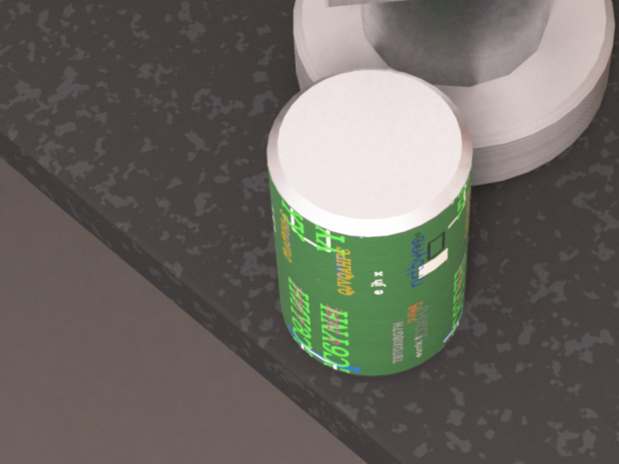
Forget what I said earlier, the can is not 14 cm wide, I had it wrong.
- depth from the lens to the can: 69 cm
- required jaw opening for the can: 7 cm
